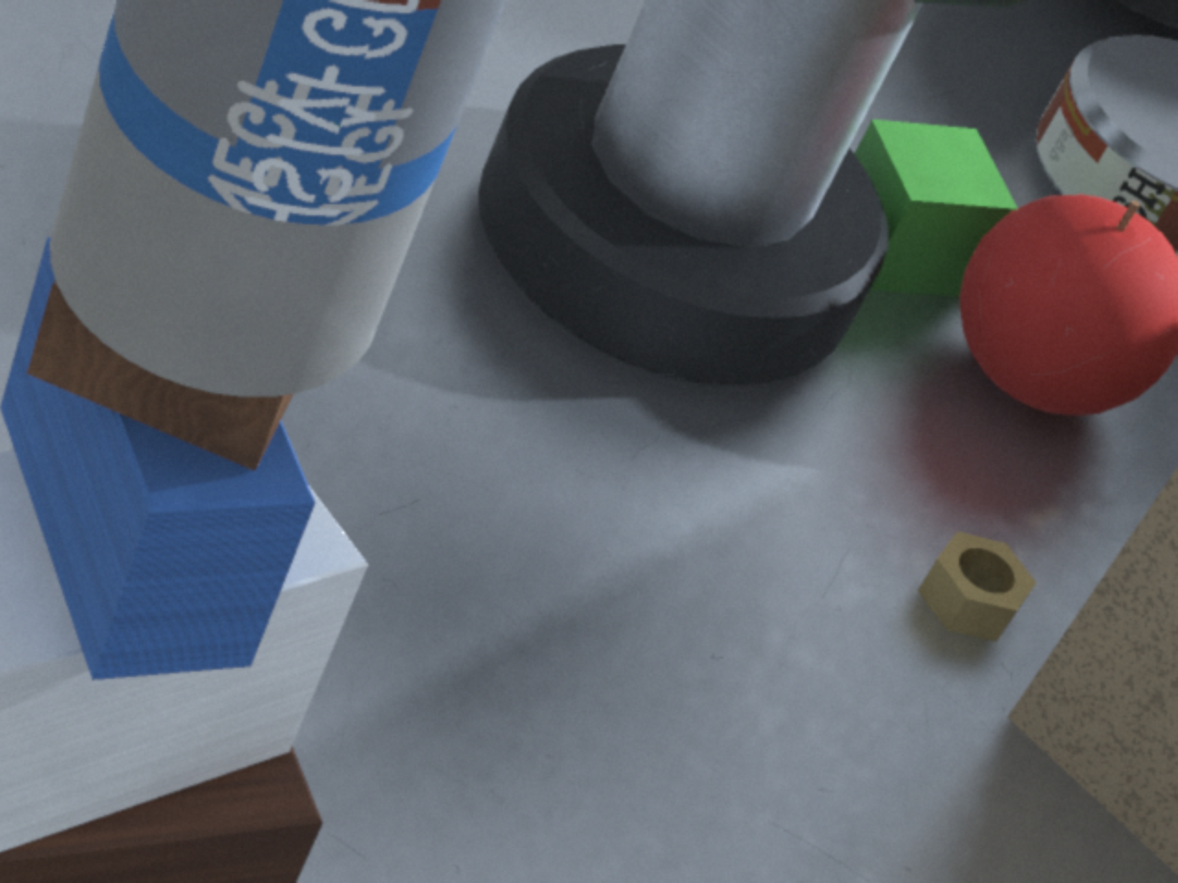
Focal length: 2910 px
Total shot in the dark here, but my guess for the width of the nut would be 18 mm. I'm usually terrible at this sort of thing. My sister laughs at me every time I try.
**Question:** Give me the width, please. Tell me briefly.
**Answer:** My estimate is 25 mm.

